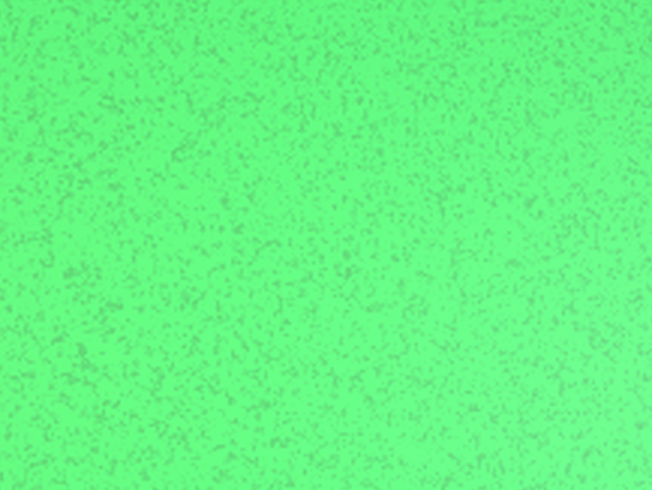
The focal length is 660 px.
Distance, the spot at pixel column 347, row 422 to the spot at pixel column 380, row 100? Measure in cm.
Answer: 9.1 centimeters
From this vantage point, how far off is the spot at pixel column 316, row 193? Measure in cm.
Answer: 18.8 centimeters
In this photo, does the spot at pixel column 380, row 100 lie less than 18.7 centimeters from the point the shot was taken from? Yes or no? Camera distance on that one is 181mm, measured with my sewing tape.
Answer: Yes
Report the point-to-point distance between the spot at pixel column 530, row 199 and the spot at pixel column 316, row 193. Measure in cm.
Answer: 5.7 centimeters
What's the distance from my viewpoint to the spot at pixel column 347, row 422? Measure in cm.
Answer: 16.3 centimeters
